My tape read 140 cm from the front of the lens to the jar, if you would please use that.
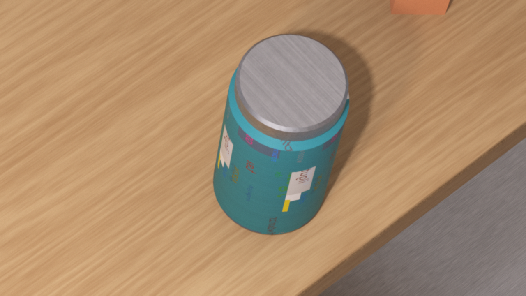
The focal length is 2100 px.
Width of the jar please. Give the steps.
Depth ≈ 140.0 cm (from the question)
Endpoints: (223, 119), (337, 148)
Size in the image = √((337 - 223)² + (148 - 119)²) = 118 px
Actual size = depth · size in the image / focal length = 140.0 · 118 / 2100 = 7.9 cm
